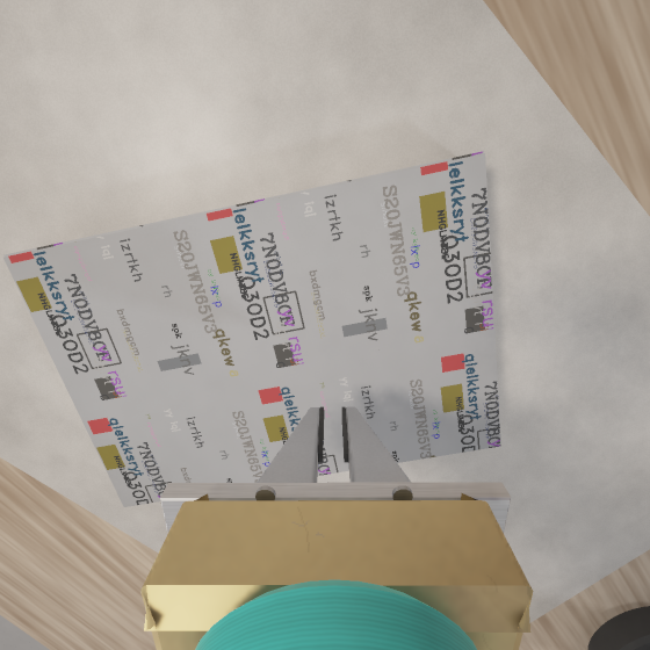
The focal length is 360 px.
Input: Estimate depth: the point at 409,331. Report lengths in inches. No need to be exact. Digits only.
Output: 7
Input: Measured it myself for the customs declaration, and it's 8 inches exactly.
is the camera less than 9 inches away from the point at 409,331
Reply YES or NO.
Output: YES
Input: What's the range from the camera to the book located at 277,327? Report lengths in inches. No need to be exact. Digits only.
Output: 8
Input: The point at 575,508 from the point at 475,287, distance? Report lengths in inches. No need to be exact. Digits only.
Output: 9
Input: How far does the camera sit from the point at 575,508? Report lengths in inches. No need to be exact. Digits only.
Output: 11
